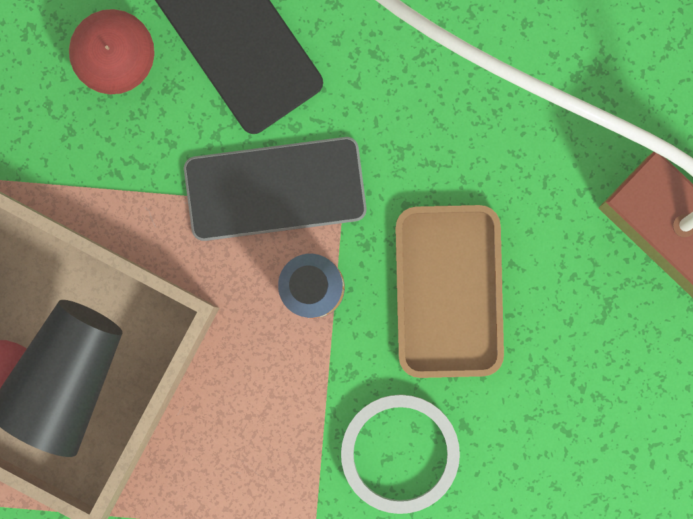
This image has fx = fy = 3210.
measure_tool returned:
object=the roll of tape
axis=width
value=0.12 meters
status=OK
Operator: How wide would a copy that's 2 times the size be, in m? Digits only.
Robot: 0.24
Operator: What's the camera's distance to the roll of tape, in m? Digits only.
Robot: 3.26
